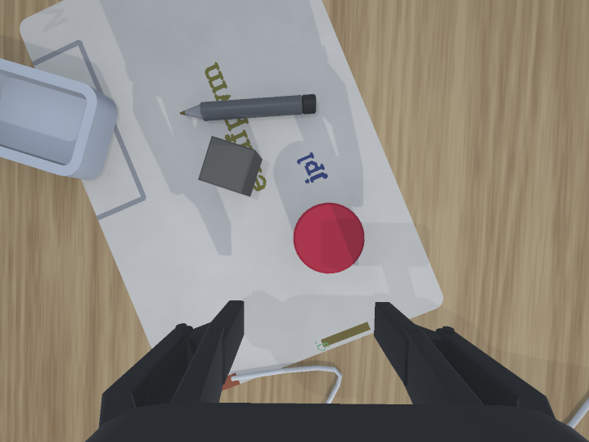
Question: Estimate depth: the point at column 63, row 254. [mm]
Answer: 187 mm

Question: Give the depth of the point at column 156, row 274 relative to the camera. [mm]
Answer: 184 mm

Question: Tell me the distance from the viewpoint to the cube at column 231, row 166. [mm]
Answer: 151 mm

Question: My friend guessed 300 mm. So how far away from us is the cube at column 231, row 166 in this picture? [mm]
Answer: 151 mm

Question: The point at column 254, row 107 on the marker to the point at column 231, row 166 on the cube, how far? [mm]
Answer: 47 mm

